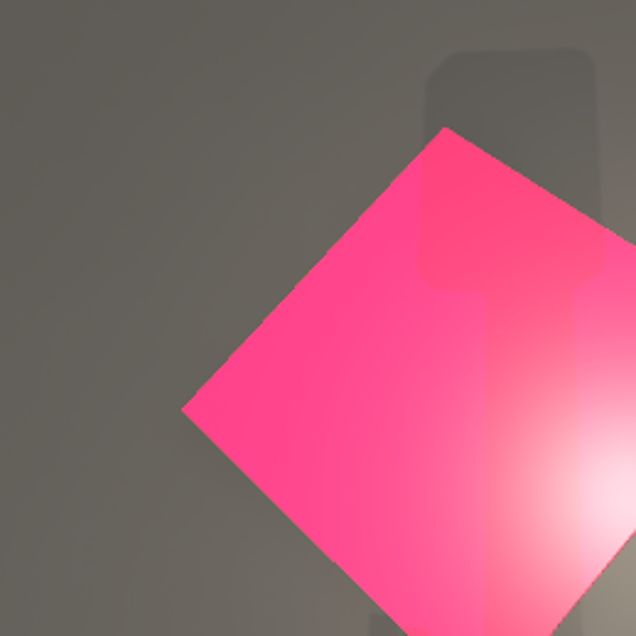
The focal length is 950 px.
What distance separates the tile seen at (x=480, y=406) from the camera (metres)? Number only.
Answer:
0.169
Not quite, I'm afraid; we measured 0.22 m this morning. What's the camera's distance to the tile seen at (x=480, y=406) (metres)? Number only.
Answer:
0.22
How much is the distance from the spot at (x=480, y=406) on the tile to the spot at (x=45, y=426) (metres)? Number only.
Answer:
0.118
